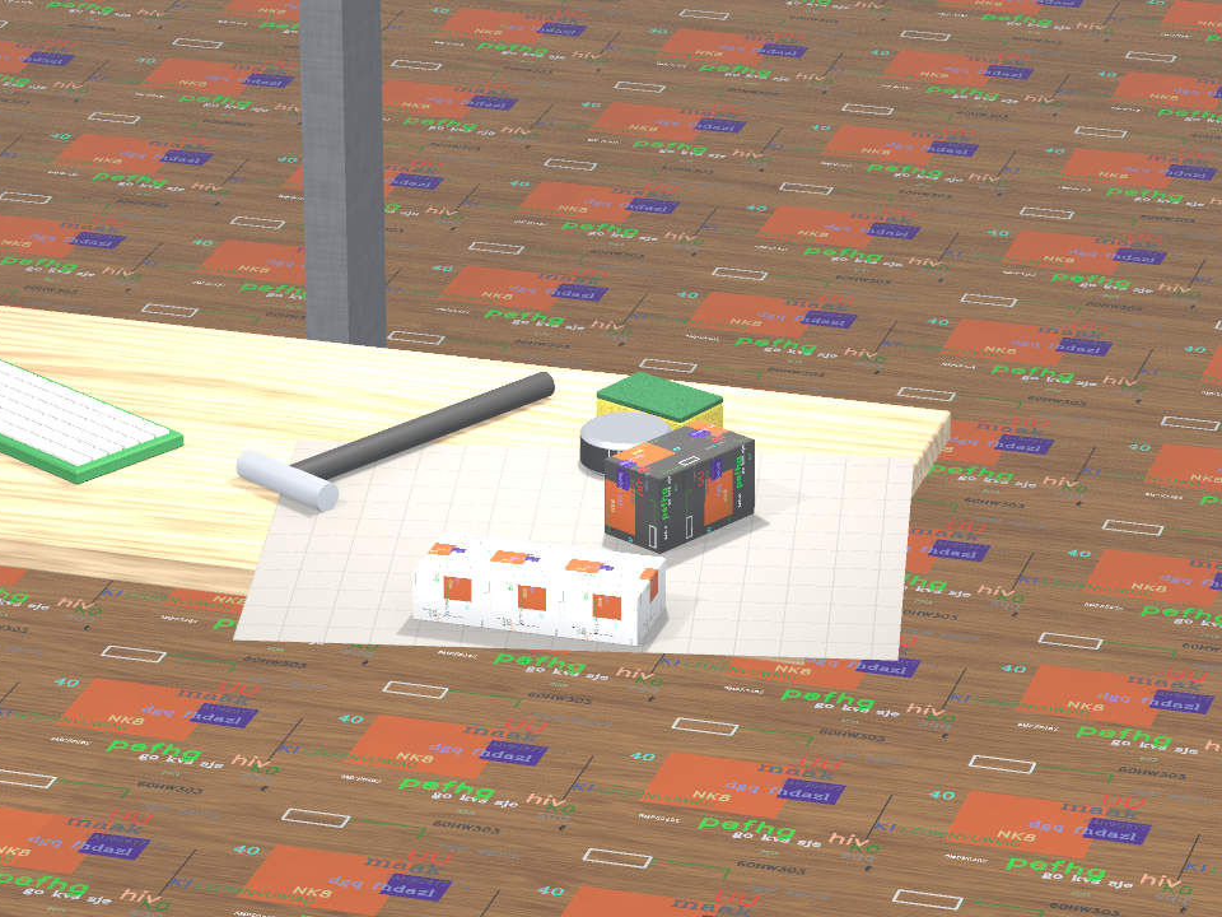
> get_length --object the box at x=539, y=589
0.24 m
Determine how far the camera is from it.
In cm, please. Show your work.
Real span: about 24.0 cm, as given
Opposite edges: (412, 573), (665, 603)
Apparent span = sqrt((665 - 412)^2 + (603 - 573)^2) = 255 px
Focal length: about 6010 px
Distance from the camera = focal length * real span / apparent span = 6010 * 24.0 / 255 = 565.6 cm
